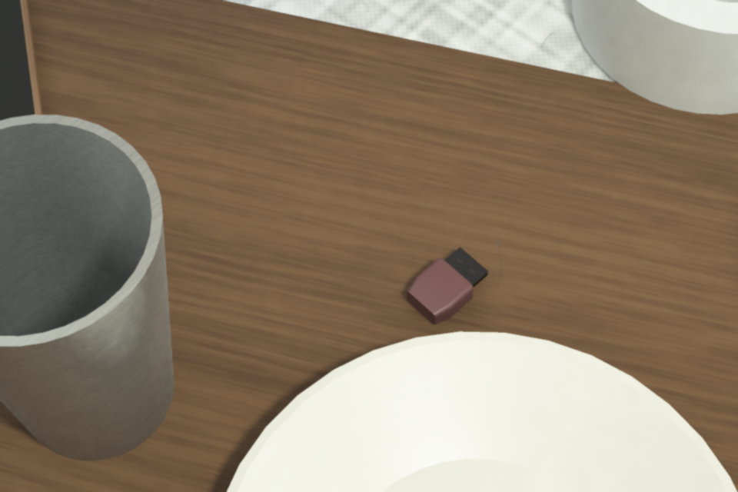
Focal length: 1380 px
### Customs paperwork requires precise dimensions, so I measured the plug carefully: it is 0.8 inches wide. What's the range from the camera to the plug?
That's 21 inches.

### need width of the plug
It's 0.8 inches.

